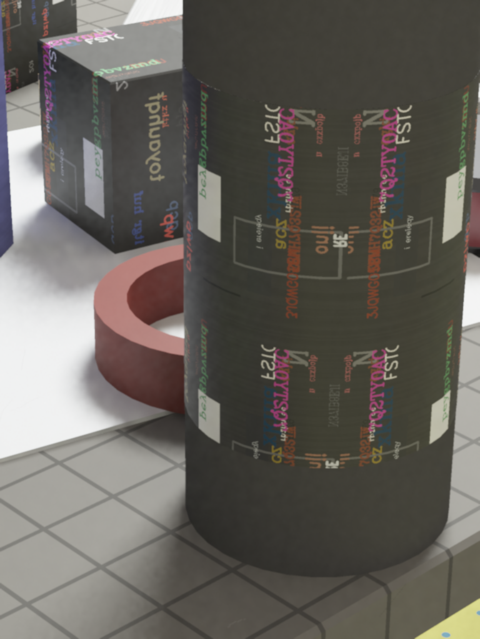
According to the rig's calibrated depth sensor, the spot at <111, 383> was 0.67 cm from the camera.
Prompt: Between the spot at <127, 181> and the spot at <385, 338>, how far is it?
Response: 0.257 metres

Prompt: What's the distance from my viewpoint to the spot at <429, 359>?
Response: 0.545 metres

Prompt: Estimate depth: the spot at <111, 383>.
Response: About 0.672 metres, going by the photo. Is 0.67 cm a typo?

